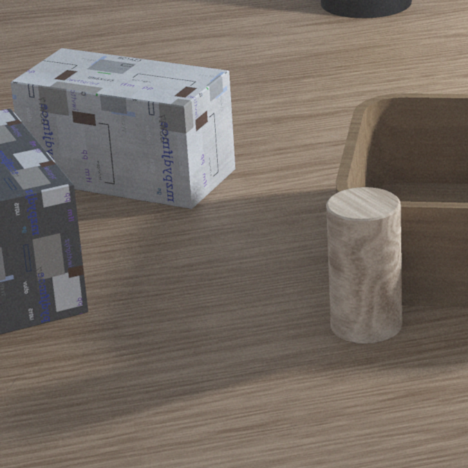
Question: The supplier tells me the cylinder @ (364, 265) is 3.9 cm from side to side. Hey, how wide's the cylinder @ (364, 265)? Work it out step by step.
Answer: Actual size = 3.9 cm (as stated)
Answer: 3.9 cm
